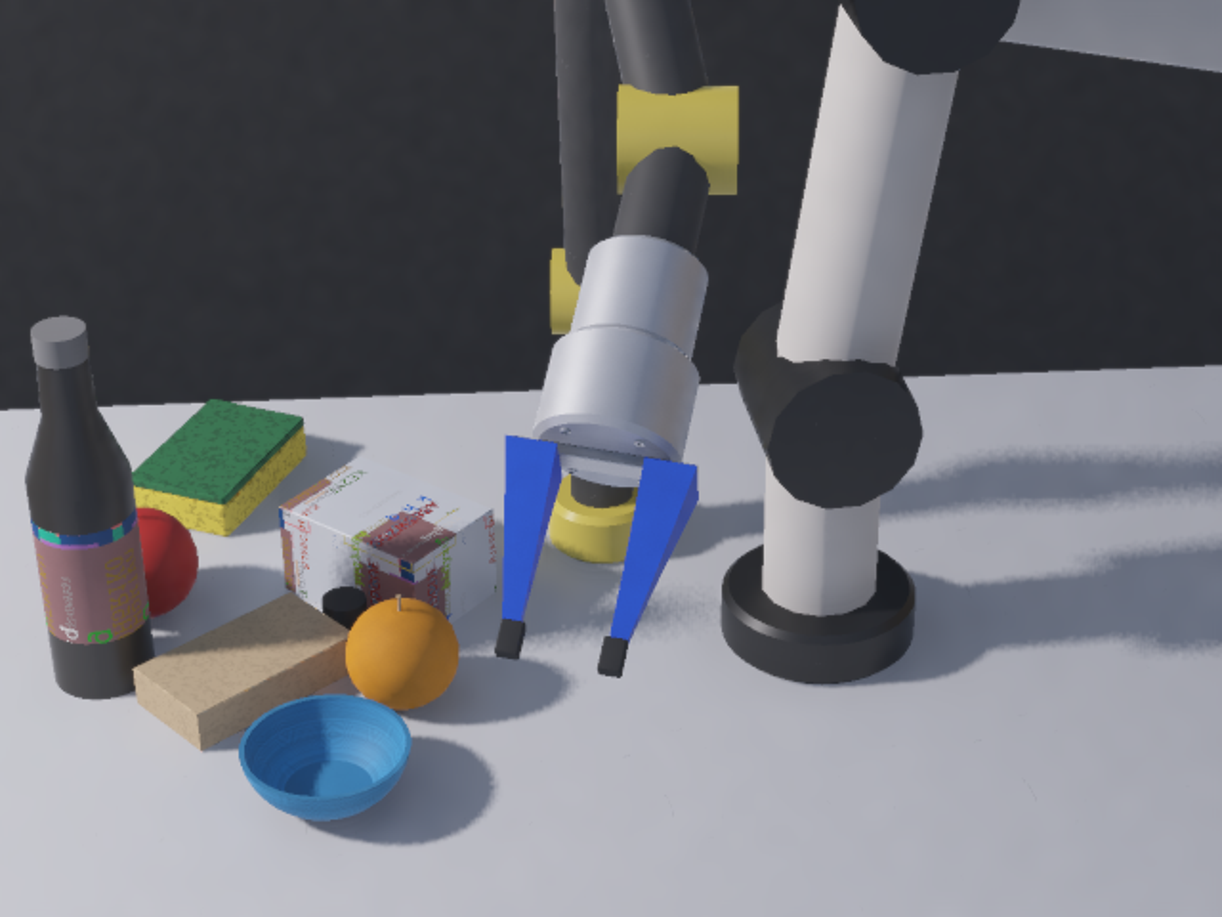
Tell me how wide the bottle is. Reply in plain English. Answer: The width of the bottle is 0.06m.
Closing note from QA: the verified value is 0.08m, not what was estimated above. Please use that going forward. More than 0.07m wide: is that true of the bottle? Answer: Yes
